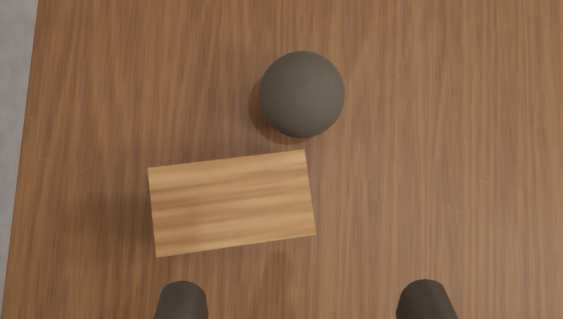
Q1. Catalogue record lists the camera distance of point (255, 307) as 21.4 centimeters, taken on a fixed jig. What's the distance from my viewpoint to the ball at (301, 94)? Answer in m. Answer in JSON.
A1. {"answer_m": 0.182}

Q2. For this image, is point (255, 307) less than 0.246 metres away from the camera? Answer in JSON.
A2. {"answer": true}

